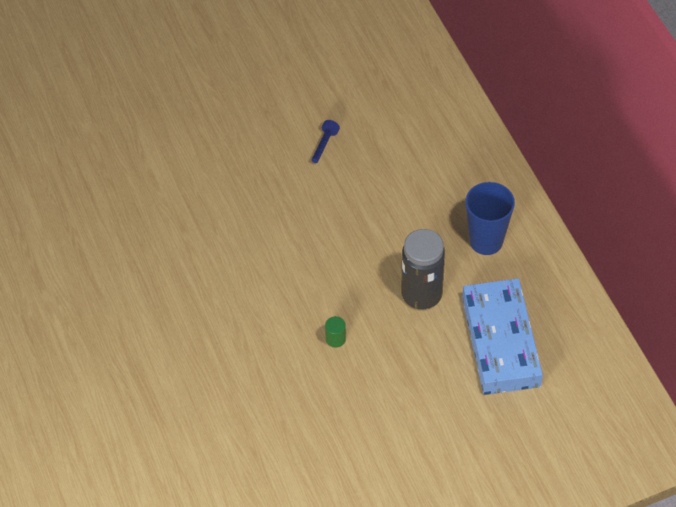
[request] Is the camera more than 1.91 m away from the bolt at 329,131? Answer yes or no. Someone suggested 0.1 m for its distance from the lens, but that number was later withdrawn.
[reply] yes
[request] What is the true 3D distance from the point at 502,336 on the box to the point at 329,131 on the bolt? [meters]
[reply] approximately 0.49 m
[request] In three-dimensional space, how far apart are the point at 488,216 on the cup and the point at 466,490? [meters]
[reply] approximately 0.47 m
